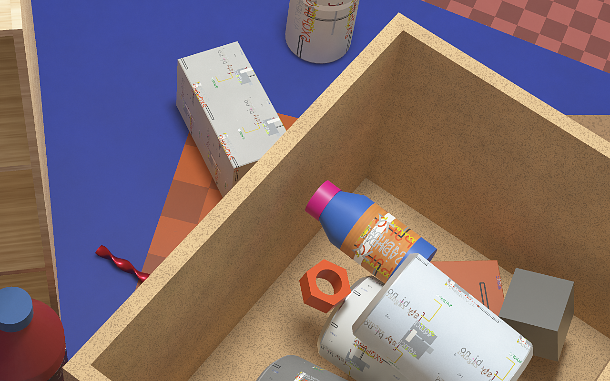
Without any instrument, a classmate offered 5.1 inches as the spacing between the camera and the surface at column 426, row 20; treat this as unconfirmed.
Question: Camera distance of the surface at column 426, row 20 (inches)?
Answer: ~53 inches

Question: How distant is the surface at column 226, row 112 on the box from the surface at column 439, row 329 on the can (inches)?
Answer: ~14.2 inches

